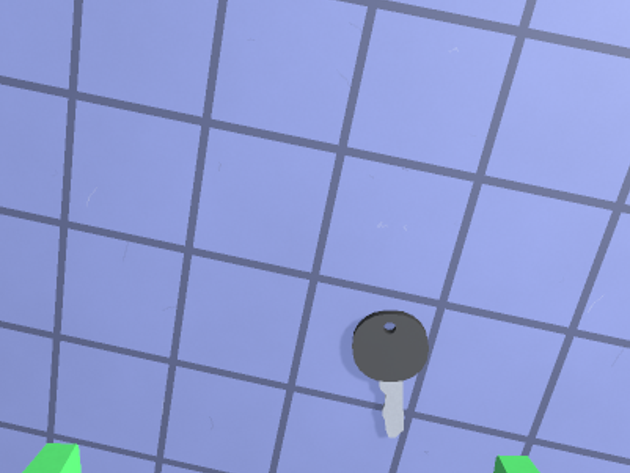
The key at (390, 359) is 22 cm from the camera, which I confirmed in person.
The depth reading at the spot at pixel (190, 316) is 22.4 cm.
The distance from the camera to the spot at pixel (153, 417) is 23.7 cm.
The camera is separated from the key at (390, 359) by 22 cm.
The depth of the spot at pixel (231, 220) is 21.3 cm.
